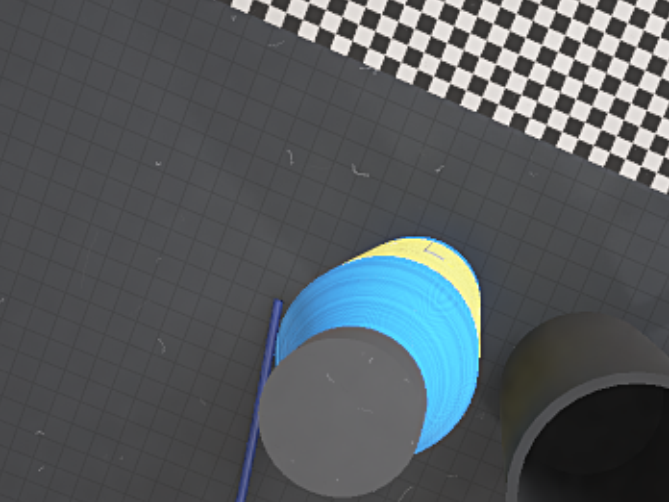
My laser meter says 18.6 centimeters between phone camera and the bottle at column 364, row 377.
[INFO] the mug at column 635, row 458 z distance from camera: 36.6 centimeters
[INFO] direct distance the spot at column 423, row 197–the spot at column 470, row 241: 3.2 centimeters
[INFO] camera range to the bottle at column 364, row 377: 18.6 centimeters
